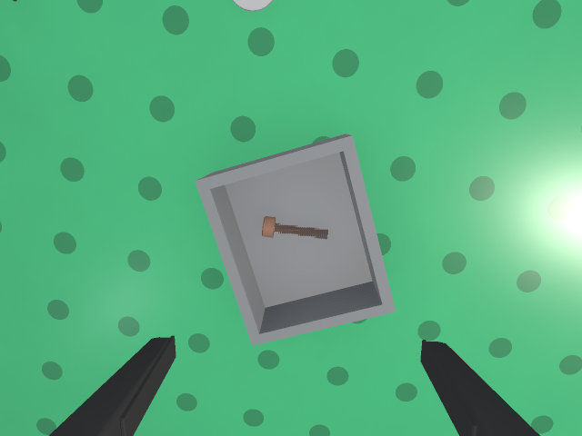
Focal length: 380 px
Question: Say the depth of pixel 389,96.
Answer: Looks like 197 mm.

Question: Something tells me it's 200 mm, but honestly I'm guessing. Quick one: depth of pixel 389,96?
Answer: It's roughly 197 mm from the lens.

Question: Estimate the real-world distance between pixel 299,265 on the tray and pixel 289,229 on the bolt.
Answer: About 25 mm apart.

